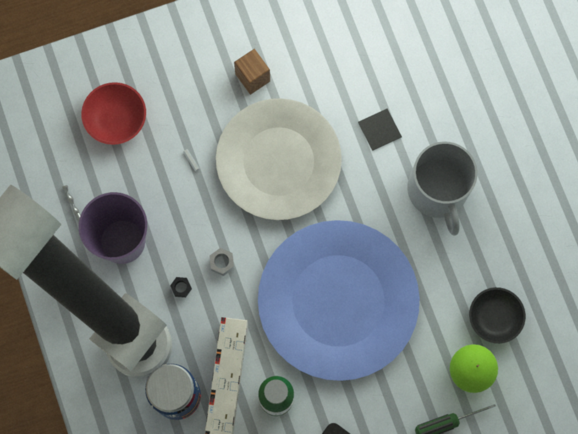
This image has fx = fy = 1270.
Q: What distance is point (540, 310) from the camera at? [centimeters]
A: 177 cm.
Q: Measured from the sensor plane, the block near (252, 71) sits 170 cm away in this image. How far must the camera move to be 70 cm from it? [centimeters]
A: 100 cm.
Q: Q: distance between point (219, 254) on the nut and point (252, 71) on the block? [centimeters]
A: 25 cm.
